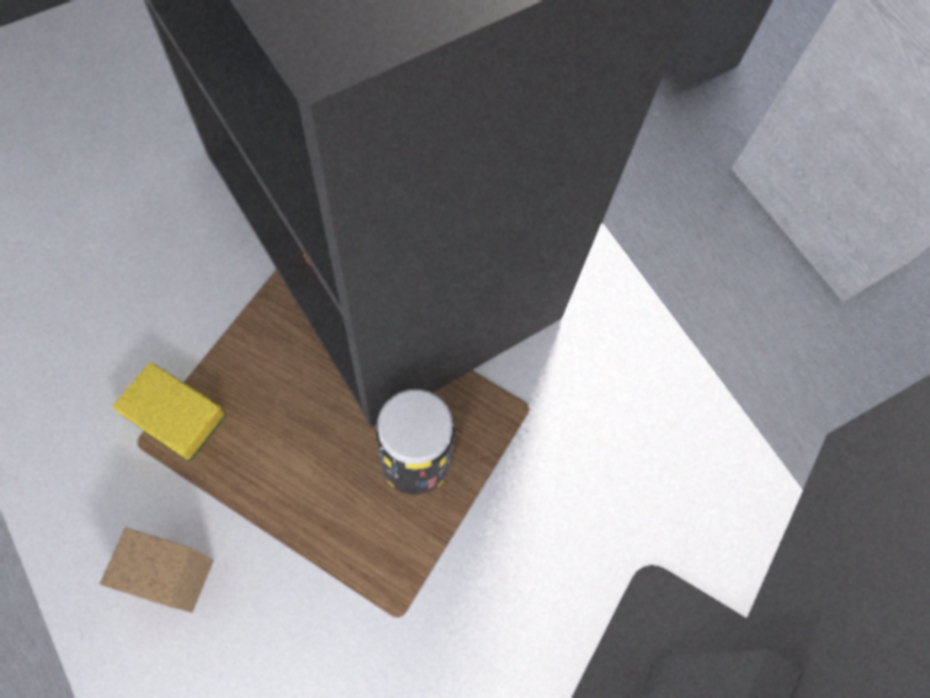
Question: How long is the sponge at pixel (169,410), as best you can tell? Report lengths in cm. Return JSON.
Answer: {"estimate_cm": 10.1}

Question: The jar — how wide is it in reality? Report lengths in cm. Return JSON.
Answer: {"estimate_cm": 6.7}

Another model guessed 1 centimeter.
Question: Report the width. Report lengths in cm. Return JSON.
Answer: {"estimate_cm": 6.7}

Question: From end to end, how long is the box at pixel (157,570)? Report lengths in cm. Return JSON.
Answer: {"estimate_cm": 9.2}

